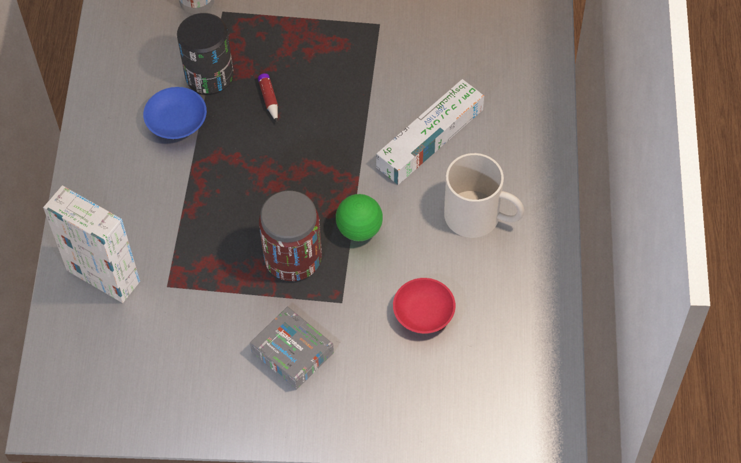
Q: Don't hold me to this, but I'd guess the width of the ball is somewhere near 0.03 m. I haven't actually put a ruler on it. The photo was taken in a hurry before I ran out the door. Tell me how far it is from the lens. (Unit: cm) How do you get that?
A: Actual size ≈ 6.5 cm
Edges: (336, 217), (382, 217)
Size in pixels = 382 − 336 = 46 px
Focal length ≈ 1550 px
Distance from the camera = focal length × actual size / size in pixels = 1550 × 6.5 / 46 = 219.0 cm
